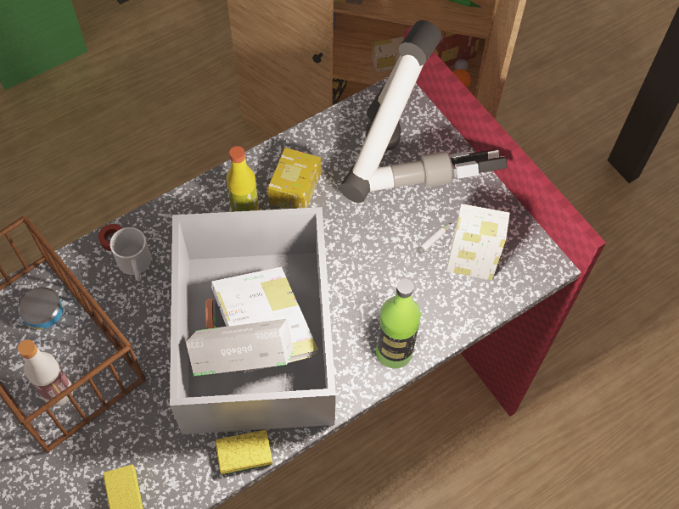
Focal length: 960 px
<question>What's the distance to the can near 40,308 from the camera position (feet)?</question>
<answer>6.4 feet</answer>
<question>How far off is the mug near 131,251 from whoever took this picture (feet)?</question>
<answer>6.8 feet</answer>
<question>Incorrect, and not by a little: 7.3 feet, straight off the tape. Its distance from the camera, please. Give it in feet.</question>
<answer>7.3 feet</answer>
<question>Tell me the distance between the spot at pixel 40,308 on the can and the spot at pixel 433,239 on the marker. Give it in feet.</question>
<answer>3 feet</answer>
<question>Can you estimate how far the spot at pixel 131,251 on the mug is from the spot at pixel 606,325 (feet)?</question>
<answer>5.8 feet</answer>
